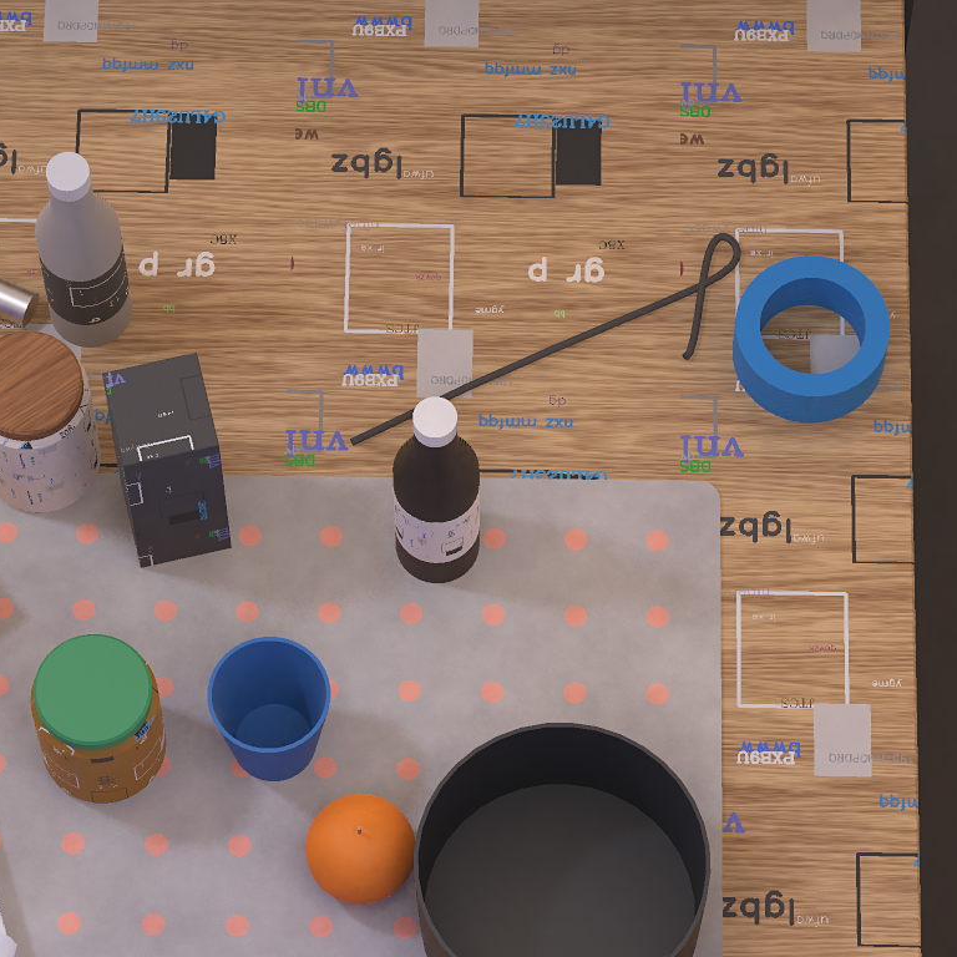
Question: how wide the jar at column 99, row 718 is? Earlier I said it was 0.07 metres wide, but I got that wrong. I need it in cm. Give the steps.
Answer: Depth ≈ 345.5 cm
Edge pixels: (36, 733), (160, 704)
Span in the image = √((160 - 36)² + (733 - 704)²) = 127 px
Focal length ≈ 5050 px
True span = depth · span in the image / focal length = 345.5 · 127 / 5050 = 8.7 cm
